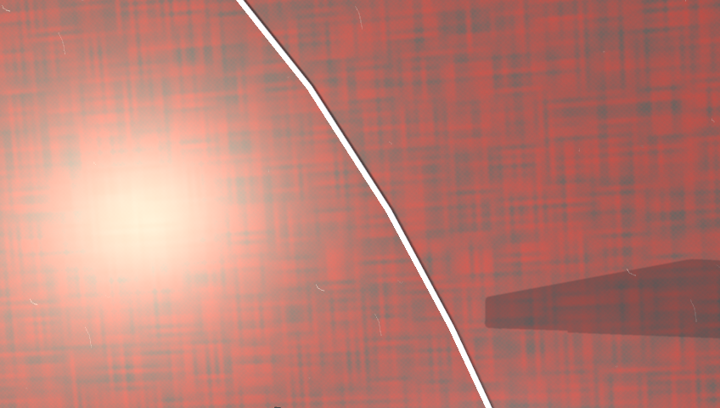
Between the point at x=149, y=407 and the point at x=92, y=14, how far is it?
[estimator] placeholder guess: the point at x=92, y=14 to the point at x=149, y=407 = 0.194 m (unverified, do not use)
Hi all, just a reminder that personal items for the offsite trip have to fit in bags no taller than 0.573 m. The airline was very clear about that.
0.213 m

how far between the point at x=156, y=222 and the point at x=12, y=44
0.122 m

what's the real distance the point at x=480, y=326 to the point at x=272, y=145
0.143 m

